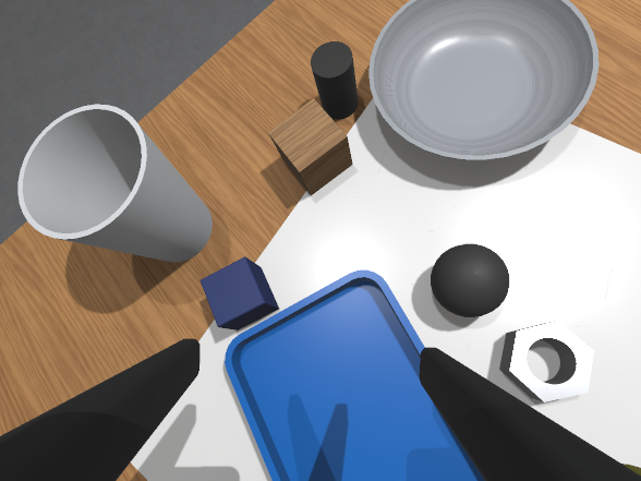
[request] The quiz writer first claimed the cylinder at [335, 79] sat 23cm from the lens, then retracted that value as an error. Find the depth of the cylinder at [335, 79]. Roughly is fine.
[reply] 25cm
